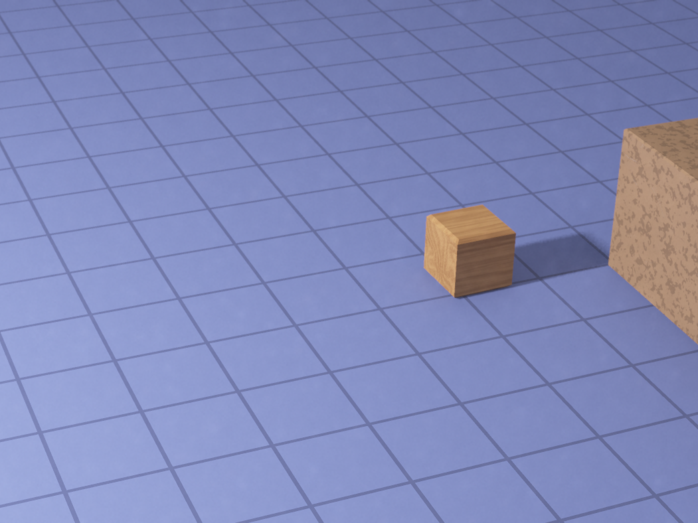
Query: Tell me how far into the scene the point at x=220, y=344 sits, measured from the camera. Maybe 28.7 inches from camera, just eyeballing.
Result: 23.7 inches.
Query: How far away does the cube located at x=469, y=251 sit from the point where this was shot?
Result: 24.7 inches.
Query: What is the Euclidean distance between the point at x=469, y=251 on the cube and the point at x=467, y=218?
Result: 0.8 inches.
